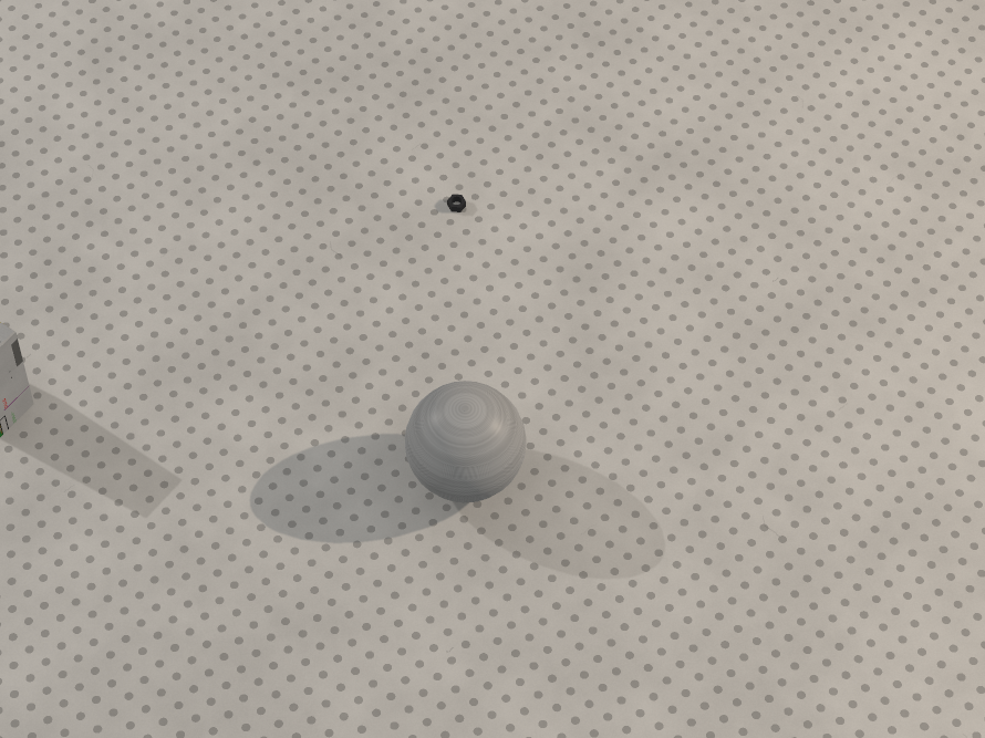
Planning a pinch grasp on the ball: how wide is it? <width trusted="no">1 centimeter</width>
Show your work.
Depth ≈ 138.3 cm
Endpoints: (412, 415), (519, 468)
Size in the image = √((519 − 412)² + (468 − 415)²) = 119 px
Focal length ≈ 2590 px
Physical size = depth × size in the image / focal length = 138.3 × 119 / 2590 = 6.4 cm
